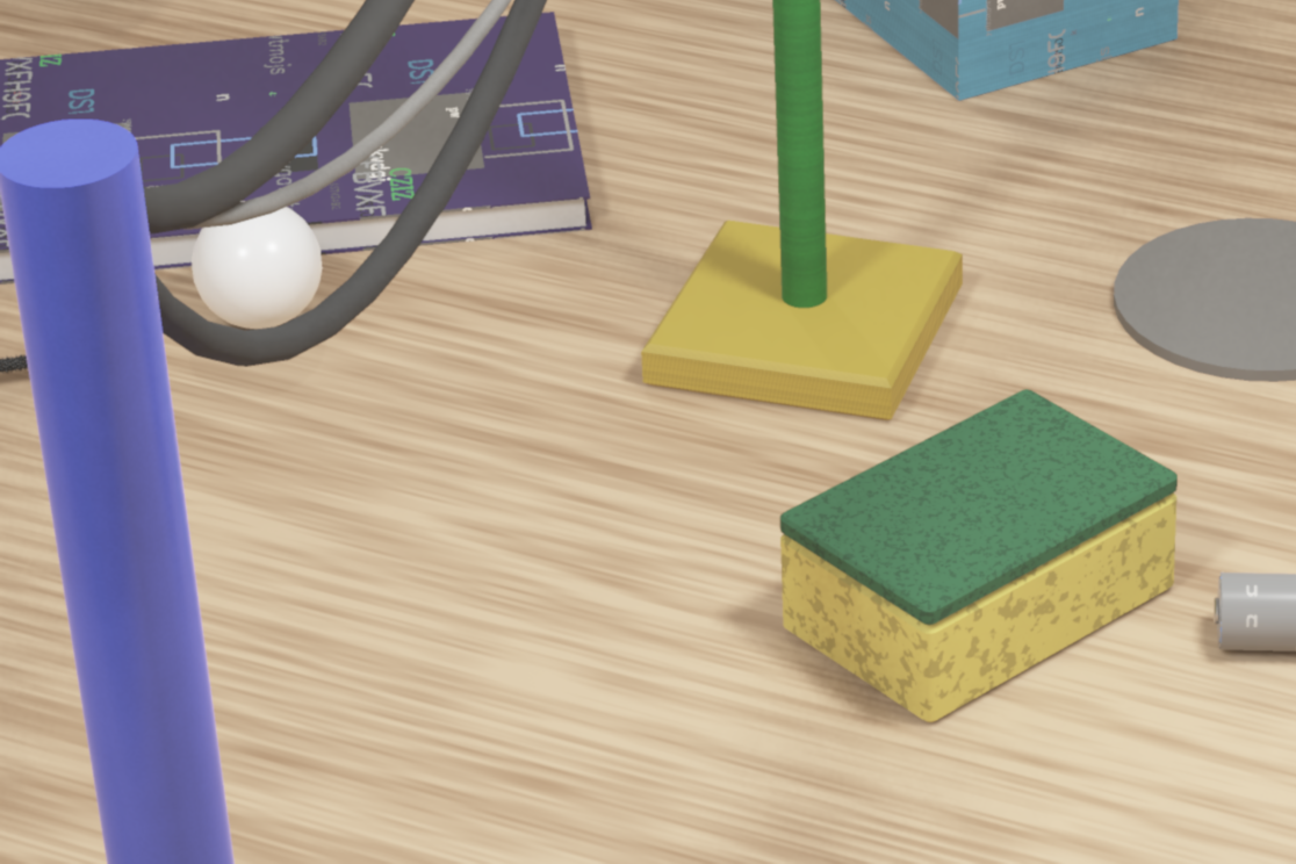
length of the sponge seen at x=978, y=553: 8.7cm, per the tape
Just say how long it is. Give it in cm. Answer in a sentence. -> It's 8.7 centimeters long.
